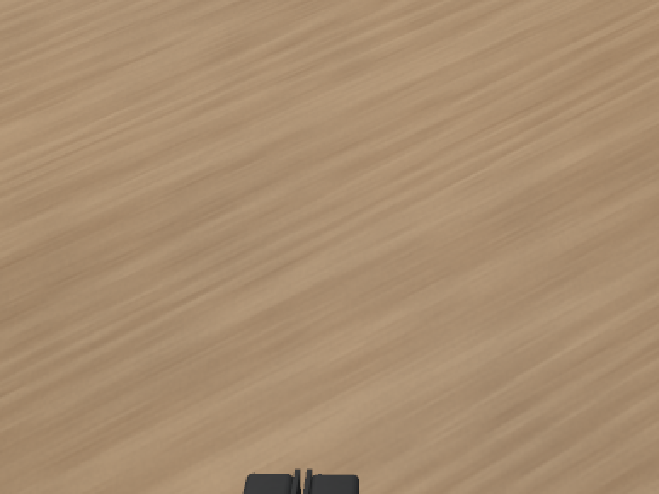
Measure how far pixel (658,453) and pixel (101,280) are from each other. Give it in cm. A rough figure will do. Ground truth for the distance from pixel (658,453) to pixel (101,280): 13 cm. 13 cm, as you mentioned.
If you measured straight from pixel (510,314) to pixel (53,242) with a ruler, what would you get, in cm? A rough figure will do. I get 11 cm.
